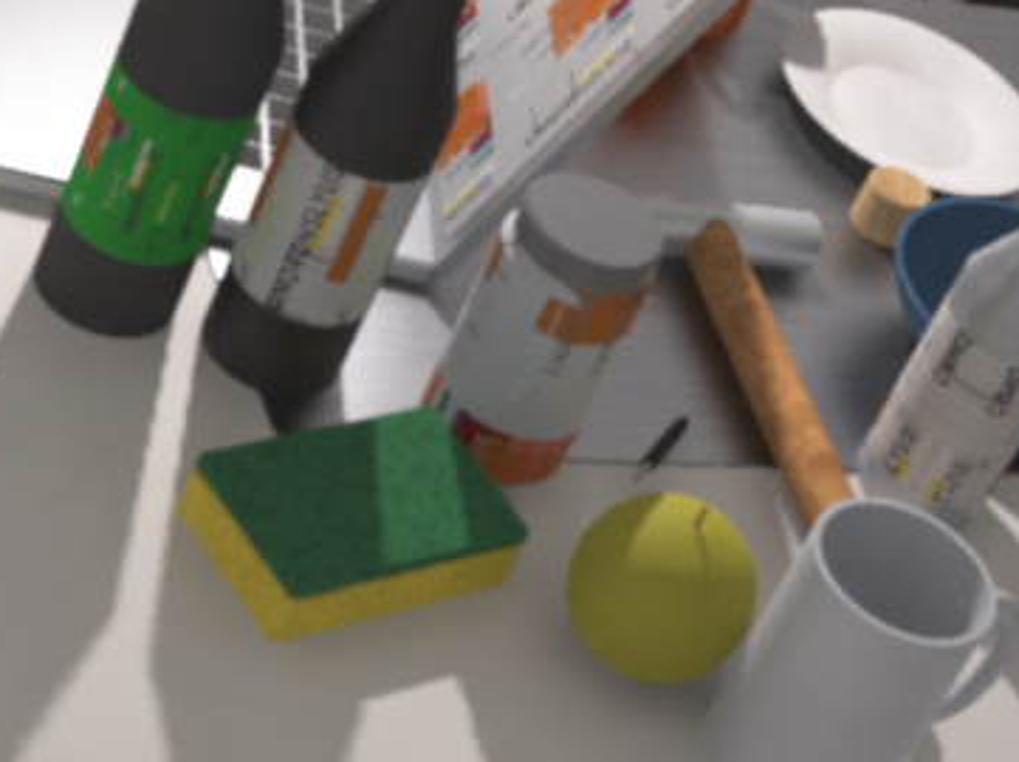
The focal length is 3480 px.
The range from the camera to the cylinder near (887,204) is 5.4 ft.
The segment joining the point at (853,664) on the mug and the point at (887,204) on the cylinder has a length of 1.3 ft.
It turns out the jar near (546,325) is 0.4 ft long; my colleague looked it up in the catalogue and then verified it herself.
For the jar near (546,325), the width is 0.2 ft.
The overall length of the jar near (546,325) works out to 0.4 ft.
